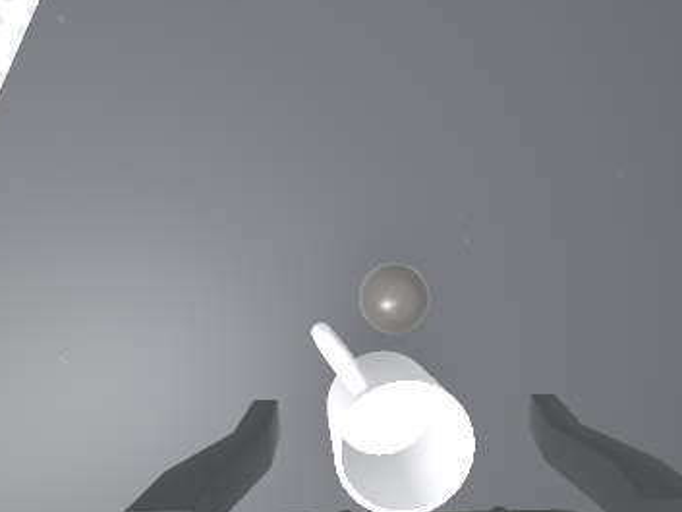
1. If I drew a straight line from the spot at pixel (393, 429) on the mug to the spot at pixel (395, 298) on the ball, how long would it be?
0.095 m
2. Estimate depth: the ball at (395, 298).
0.282 m
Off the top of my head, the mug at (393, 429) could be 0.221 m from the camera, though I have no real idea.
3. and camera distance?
0.319 m
